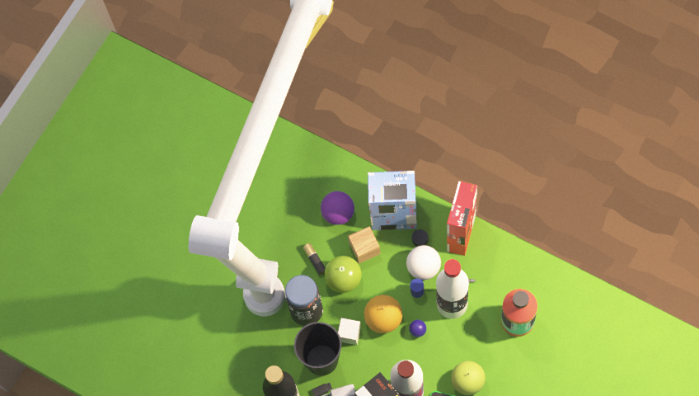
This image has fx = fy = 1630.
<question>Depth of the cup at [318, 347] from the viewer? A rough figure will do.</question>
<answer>3.1 m</answer>
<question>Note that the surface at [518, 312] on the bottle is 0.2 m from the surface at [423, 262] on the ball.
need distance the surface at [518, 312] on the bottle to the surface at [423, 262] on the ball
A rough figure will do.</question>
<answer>0.2 m</answer>
